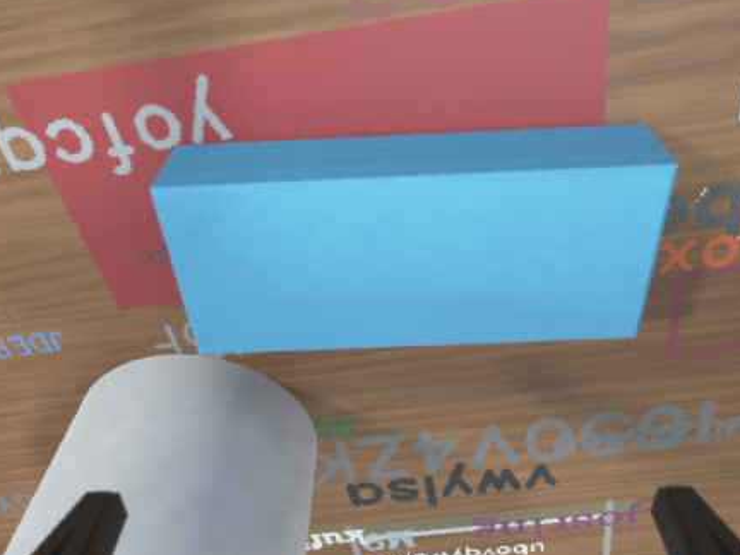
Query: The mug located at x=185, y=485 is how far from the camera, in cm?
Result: 16.8cm
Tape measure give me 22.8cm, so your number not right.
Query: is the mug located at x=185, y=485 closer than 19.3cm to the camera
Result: nope
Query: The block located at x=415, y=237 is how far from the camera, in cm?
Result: 20.1cm
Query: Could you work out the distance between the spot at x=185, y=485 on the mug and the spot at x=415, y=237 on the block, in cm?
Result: 12cm
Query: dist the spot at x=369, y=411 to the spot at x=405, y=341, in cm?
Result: 8.3cm
